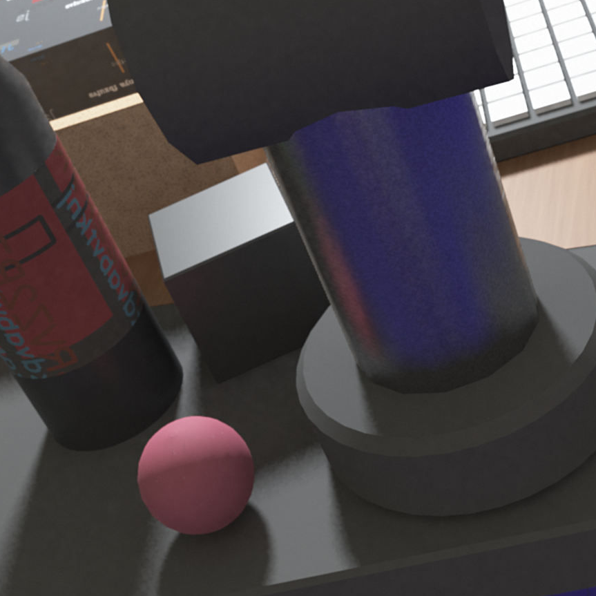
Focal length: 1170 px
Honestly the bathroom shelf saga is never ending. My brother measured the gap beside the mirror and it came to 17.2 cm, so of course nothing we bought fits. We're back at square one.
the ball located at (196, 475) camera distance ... 37.8 cm.
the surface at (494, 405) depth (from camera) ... 35.1 cm.
